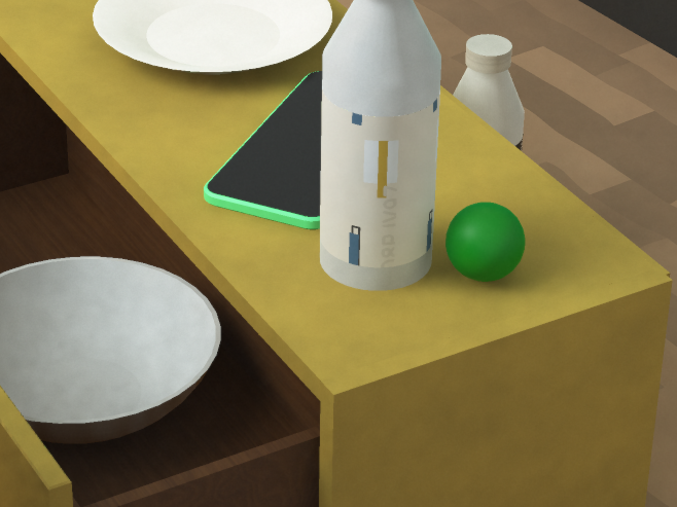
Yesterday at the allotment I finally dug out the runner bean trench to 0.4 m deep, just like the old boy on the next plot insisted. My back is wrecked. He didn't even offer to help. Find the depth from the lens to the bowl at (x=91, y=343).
roughly 1.39 m
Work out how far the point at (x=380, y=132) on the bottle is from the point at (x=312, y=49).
roughly 0.288 m
